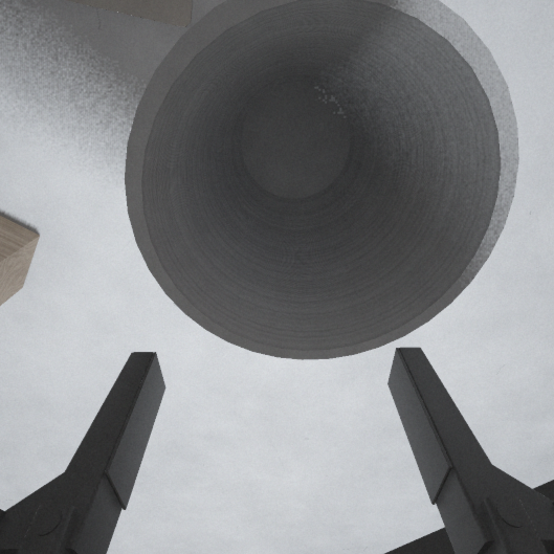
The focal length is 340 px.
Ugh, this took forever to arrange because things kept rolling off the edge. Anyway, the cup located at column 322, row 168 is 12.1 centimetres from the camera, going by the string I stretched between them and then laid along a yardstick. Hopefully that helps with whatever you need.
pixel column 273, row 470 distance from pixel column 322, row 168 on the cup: 19.2 centimetres.
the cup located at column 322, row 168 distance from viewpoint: 12.1 centimetres.
